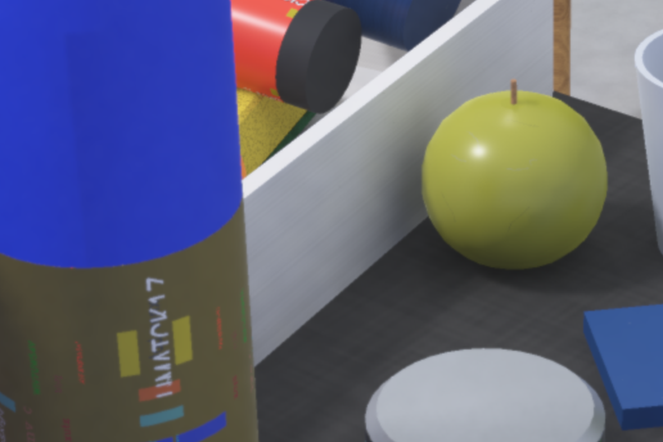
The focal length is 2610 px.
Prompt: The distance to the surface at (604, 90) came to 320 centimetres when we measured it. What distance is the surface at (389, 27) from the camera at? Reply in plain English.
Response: 125 centimetres.

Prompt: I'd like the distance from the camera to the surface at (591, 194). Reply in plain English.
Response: The camera is 116.3 centimetres from the surface at (591, 194).

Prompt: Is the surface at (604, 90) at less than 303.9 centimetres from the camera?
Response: No

